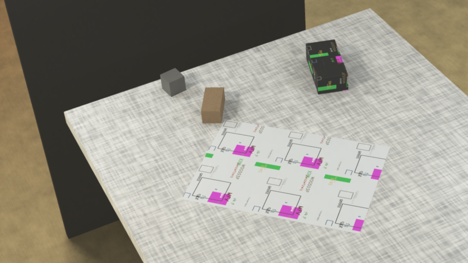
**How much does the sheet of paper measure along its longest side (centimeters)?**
30 centimeters.

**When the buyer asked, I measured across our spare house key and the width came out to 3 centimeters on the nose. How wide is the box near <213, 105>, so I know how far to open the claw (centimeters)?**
4 centimeters.

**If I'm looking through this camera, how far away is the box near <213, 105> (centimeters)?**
177 centimeters.

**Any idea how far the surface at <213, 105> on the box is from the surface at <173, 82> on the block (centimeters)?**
10 centimeters.

